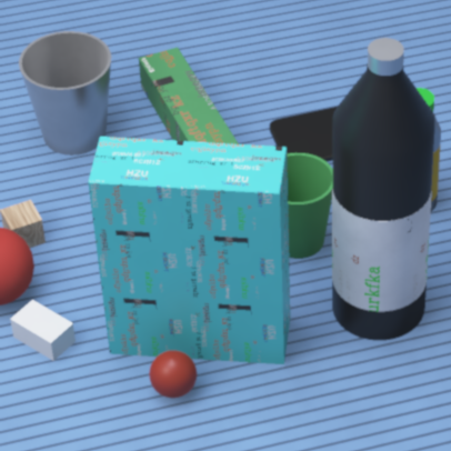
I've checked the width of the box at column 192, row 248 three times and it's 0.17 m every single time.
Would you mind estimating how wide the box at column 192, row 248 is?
0.17 m
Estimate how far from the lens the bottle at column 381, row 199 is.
1.62 m
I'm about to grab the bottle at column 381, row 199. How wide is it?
0.09 m
